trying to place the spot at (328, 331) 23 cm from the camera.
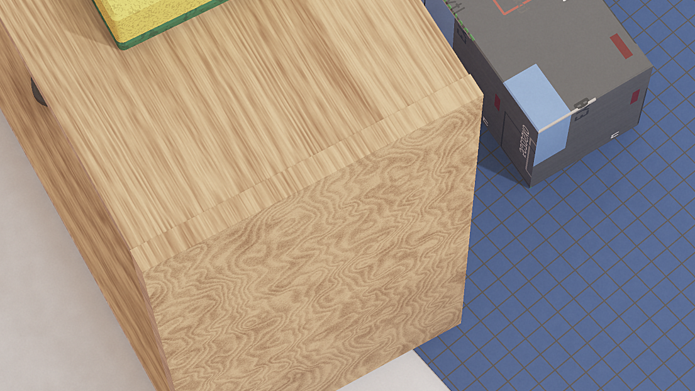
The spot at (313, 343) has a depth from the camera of 106.7 cm.
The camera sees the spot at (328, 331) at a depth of 106.4 cm.
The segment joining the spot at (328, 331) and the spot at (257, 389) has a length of 4.9 cm.
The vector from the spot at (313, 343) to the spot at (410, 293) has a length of 5.3 cm.
